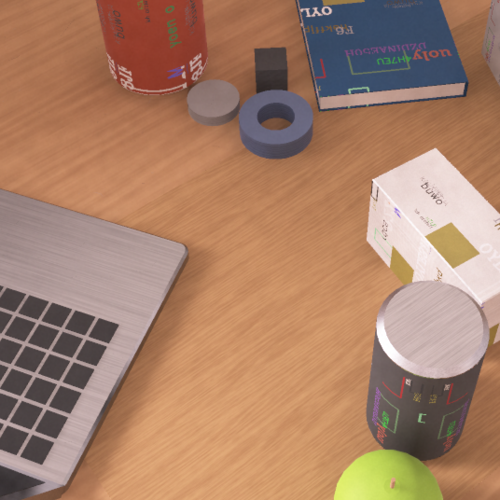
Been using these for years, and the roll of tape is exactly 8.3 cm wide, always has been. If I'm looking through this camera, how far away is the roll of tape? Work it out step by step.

True span ≈ 8.3 cm (given)
Opposite edges: (239, 124), (312, 124)
Apparent span = 312 − 239 = 73 px
Focal length ≈ 970 px
Depth = focal length × true span ÷ apparent span = 970 × 8.3 ÷ 73 = 110.3 cm
